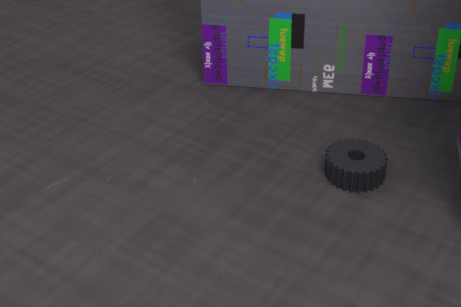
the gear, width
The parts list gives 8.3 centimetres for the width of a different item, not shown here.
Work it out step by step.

Depth ≈ 29.4 cm
Opposite edges: (324, 163), (386, 168)
Size in the image = √((386 - 324)² + (168 - 163)²) = 62 px
Focal length ≈ 650 px
Real size = depth · size in the image / focal length = 29.4 · 62 / 650 = 2.8 cm
